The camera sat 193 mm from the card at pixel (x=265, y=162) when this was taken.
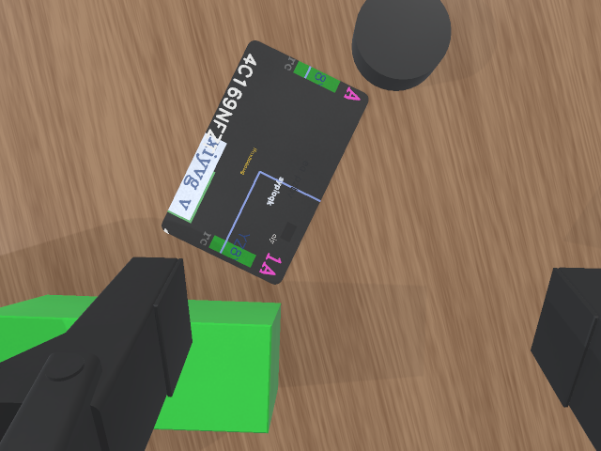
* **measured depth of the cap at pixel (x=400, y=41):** 176 mm.
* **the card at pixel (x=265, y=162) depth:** 193 mm.
